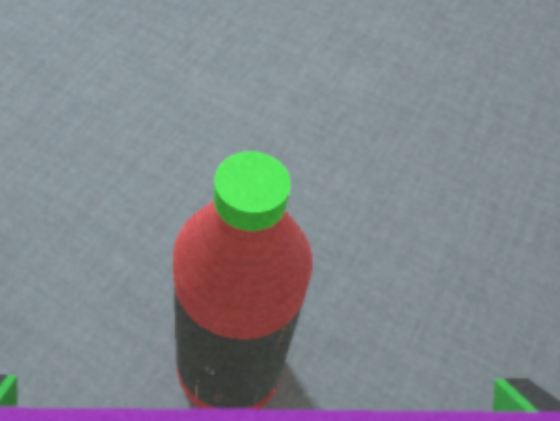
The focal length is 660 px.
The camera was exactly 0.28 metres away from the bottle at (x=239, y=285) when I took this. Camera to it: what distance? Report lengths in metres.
From what you told me, 0.28 metres.
